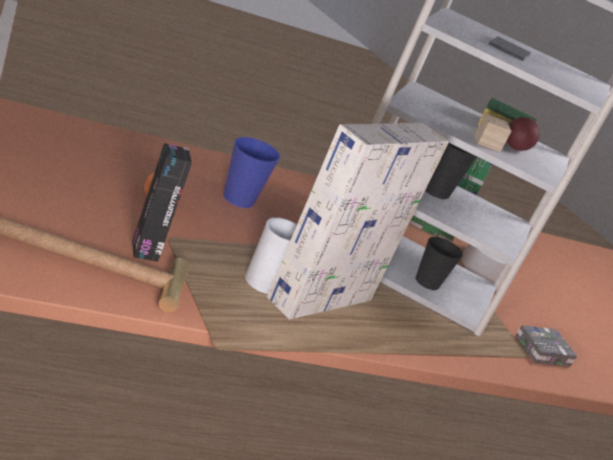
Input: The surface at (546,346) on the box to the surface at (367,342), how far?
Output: 1.2 ft.
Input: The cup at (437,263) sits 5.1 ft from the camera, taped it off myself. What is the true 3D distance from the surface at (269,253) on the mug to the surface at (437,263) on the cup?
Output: 1.1 ft.
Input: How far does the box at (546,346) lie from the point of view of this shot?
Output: 5.1 ft.
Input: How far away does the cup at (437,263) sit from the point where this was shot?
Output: 5.1 ft.
